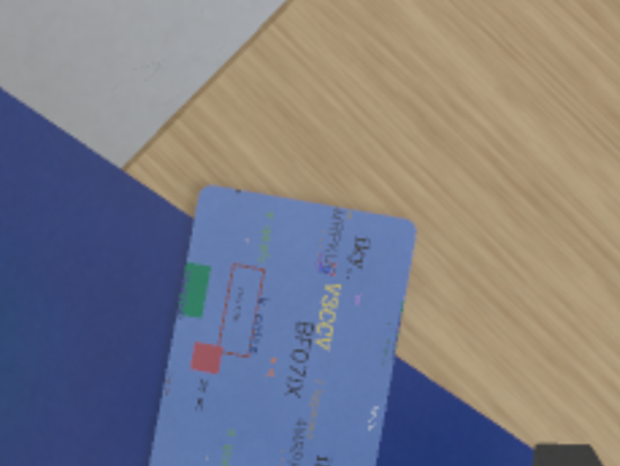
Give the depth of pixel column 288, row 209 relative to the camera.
The camera is 31.3 cm from pixel column 288, row 209.
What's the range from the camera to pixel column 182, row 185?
Somewhere near 31.7 cm.
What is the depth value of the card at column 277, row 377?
Maybe 31.1 cm.
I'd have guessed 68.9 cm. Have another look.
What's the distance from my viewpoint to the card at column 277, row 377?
The card at column 277, row 377 sits about 31.1 cm away.
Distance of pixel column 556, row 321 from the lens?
That's 30.9 cm.
